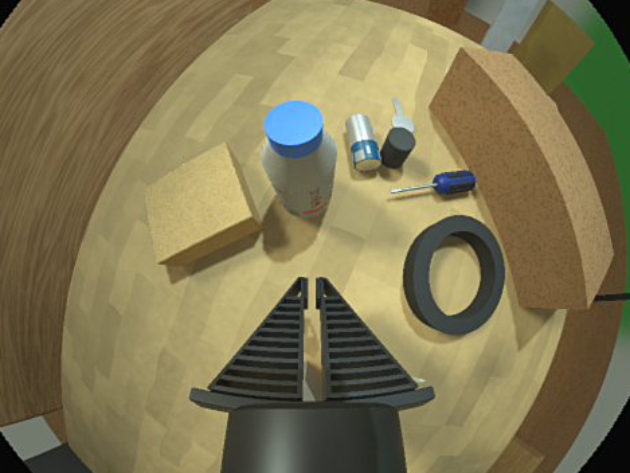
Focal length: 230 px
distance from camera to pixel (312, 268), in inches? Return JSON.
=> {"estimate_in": 7.5}
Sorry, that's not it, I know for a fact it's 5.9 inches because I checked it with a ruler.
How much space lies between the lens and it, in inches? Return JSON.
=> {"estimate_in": 5.9}
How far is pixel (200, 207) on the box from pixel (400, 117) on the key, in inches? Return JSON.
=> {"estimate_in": 6.8}
